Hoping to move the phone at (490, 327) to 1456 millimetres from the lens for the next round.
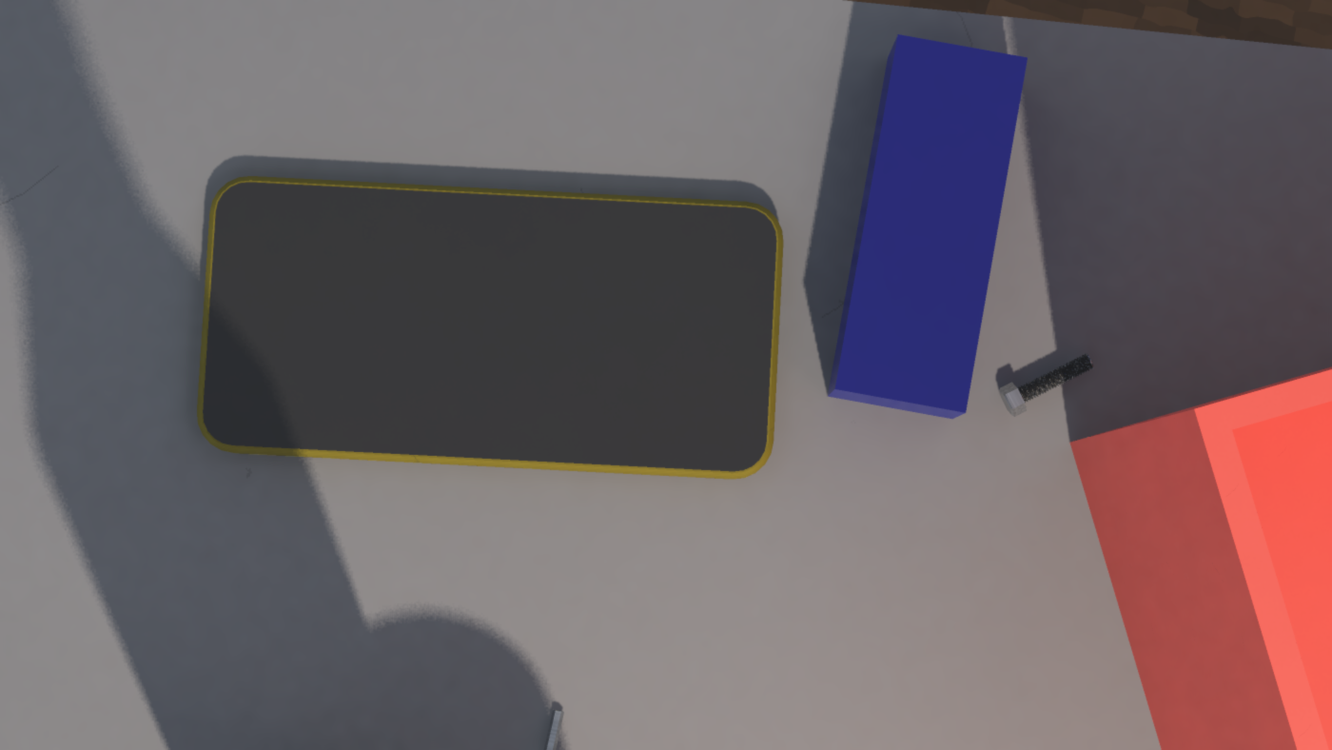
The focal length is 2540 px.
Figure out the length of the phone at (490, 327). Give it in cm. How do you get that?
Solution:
Depth ≈ 70.9 cm
Opposite edges: (203, 312), (777, 342)
Apparent span = √((777 − 203)² + (342 − 312)²) = 575 px
Actual span = depth × apparent span ÷ focal length = 70.9 × 575 ÷ 2540 = 16.1 cm
